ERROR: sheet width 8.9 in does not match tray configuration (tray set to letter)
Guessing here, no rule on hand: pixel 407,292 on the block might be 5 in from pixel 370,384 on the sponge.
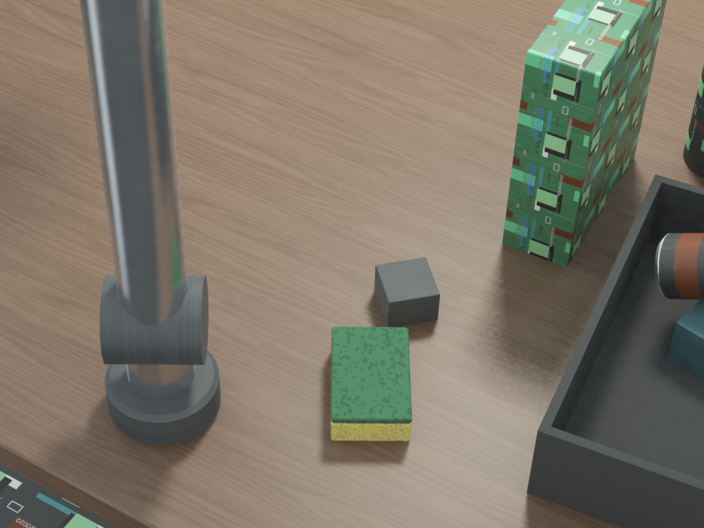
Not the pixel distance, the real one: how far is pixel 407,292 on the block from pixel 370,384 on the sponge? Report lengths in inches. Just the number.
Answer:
3.9
